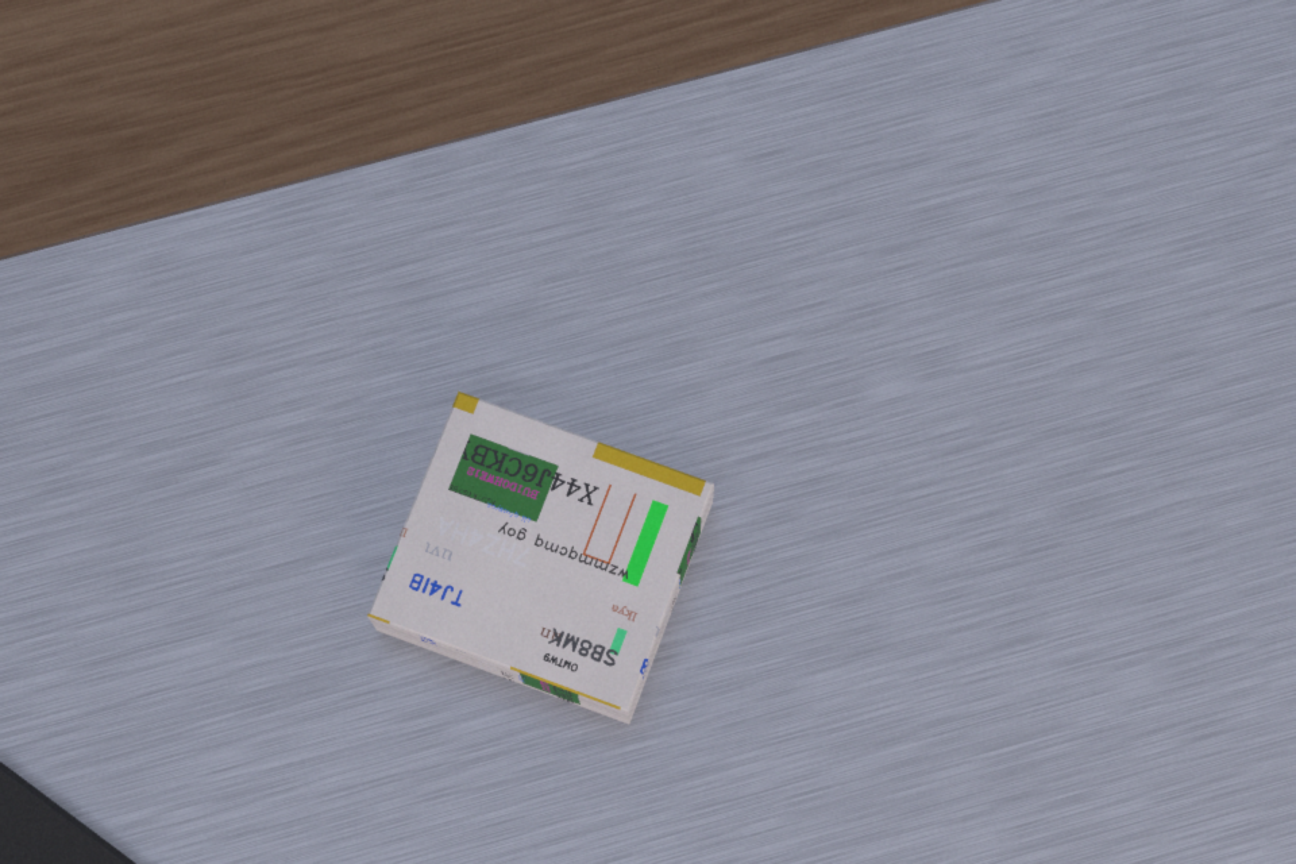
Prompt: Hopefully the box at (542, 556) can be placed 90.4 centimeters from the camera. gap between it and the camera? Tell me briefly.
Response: That's 74.7 centimeters.

